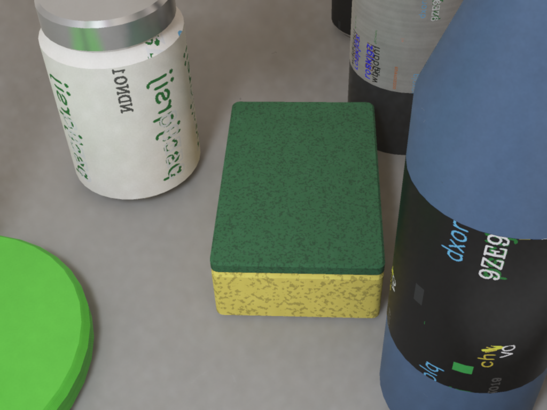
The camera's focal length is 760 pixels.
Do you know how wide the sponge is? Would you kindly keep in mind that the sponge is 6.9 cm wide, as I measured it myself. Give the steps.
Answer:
Real size ≈ 6.9 cm (as stated)
There's nothing to calculate: the width is 6.9 cm.
